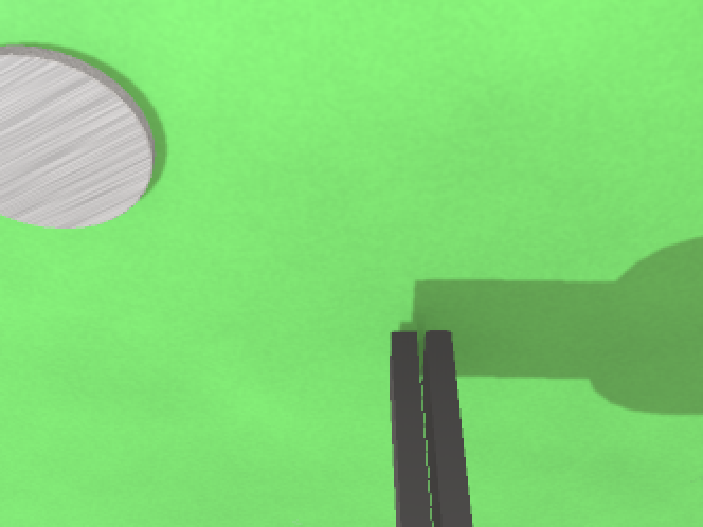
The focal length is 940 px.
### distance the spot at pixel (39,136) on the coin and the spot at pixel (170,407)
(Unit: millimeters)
53 mm

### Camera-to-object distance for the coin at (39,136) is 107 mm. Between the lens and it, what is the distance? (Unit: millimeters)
107 mm

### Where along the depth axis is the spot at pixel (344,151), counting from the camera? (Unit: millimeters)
110 mm

